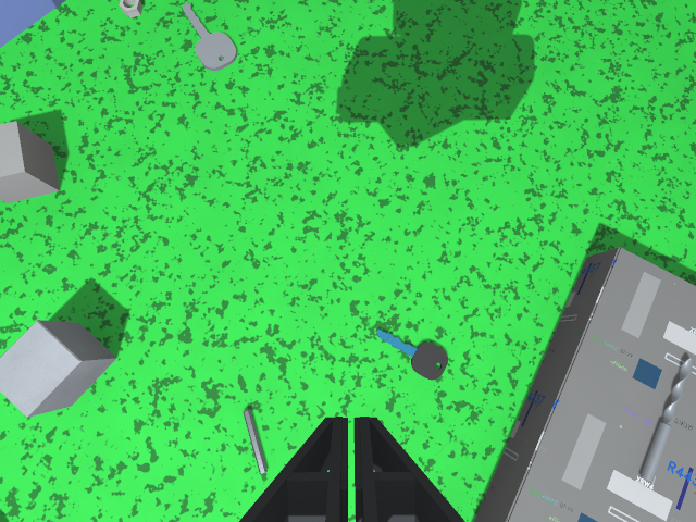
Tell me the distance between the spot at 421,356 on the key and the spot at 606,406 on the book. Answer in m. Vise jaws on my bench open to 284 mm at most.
About 0.107 m, straight-line.
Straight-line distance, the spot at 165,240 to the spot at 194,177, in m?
I get 0.047 m.
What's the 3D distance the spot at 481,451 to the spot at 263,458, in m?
approx 0.135 m
